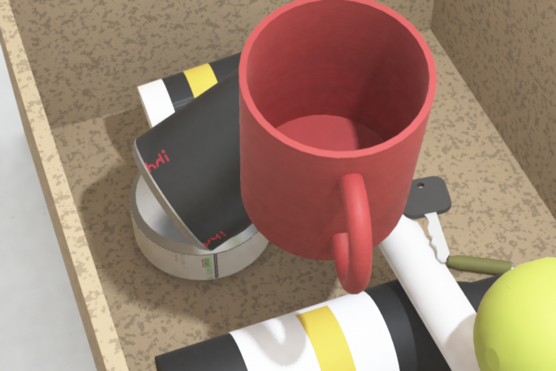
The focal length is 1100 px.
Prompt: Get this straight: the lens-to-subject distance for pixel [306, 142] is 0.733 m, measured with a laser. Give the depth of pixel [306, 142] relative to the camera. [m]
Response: 0.733 m

